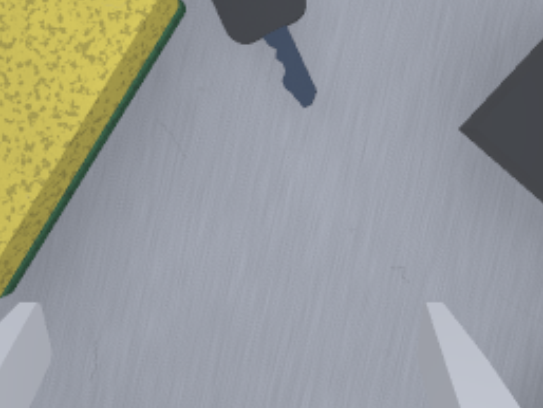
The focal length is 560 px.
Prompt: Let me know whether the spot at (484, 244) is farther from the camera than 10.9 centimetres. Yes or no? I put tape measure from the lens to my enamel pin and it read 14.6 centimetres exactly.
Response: Yes

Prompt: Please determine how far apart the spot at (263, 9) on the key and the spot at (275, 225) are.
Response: 6.4 centimetres

